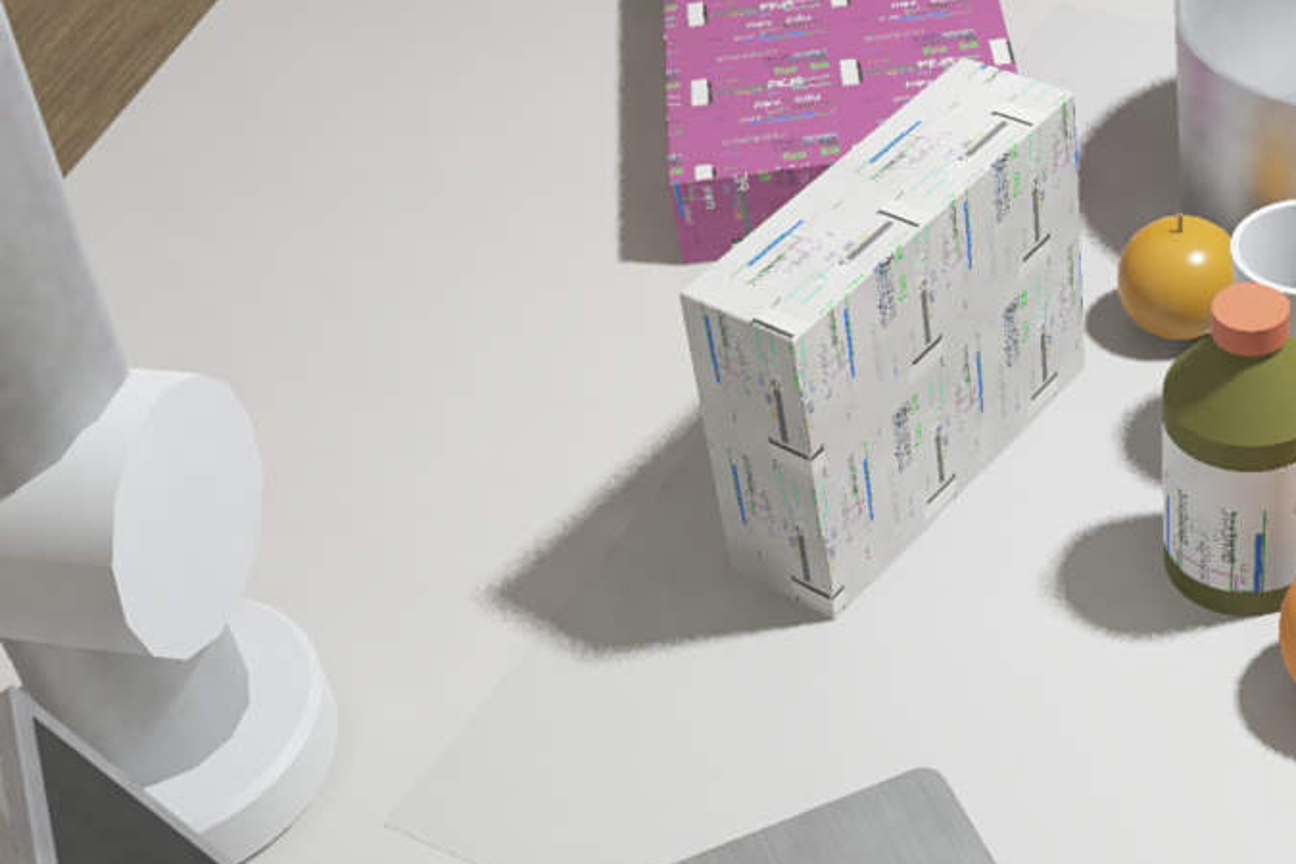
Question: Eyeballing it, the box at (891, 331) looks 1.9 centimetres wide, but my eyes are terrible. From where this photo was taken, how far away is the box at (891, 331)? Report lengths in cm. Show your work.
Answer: Physical size ≈ 22.4 cm
Edges: (718, 494), (1074, 138)
Size in the image = √((1074 − 718)² + (494 − 138)²) = 503 px
Focal length ≈ 2200 px
Distance from the camera = focal length × physical size / size in the image = 2200 × 22.4 / 503 = 98.0 cm
